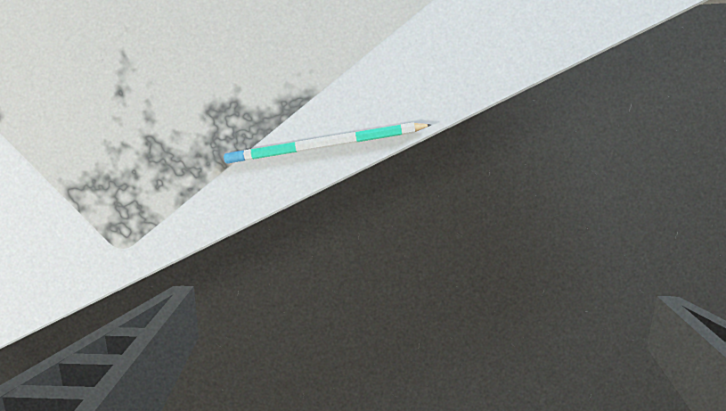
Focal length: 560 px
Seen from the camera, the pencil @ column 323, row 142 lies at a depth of 38.8 cm.
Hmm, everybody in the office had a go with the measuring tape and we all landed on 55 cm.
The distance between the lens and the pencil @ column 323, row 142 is 55 cm.
